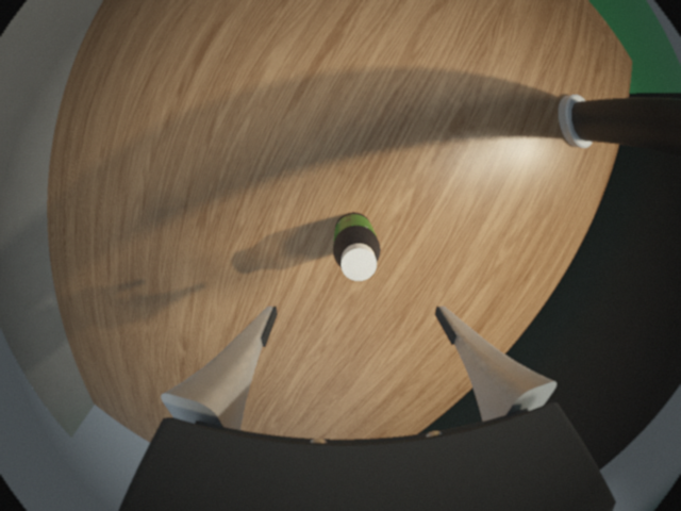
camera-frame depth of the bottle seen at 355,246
8.5 inches
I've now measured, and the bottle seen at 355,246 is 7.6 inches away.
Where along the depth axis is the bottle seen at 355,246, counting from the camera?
7.6 inches
